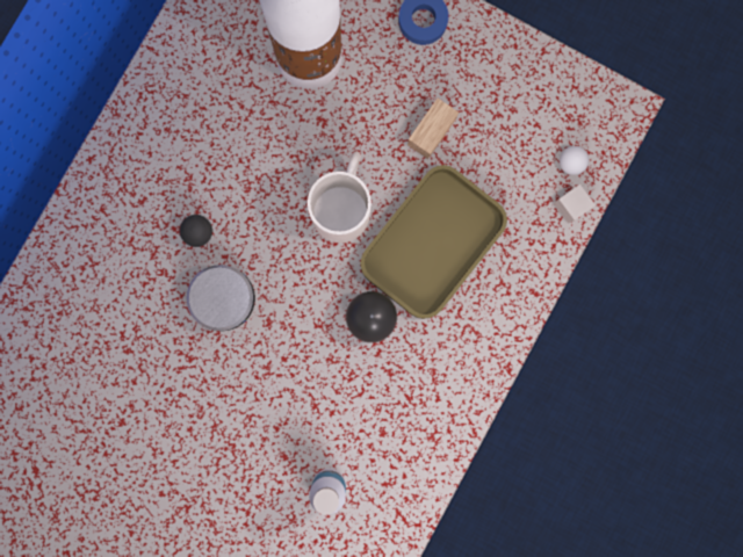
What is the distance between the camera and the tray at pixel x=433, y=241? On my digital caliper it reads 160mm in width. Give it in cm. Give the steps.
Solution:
True span = 16.0 cm (as stated)
Endpoints: (396, 212), (470, 271)
Span in pixels = sqrt((470 - 396)^2 + (271 - 212)^2) = 95 px
Focal length ≈ 870 px
Distance = focal length * true span / span in pixels = 870 * 16.0 / 95 = 146.5 cm
